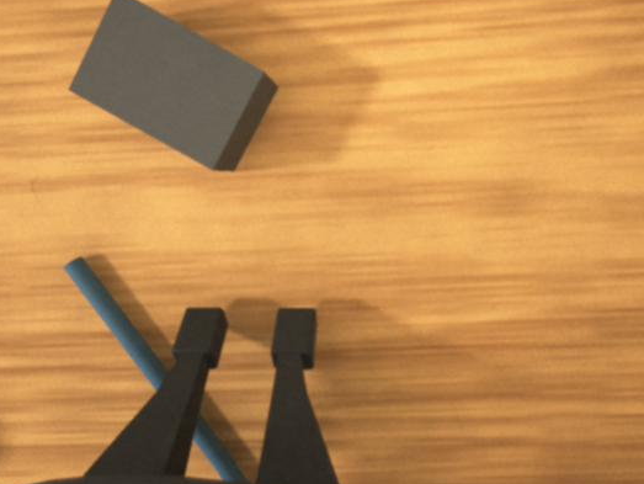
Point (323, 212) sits 13.7 centimeters from the camera.
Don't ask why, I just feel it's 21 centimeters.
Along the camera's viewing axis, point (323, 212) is 13.7 centimeters out.
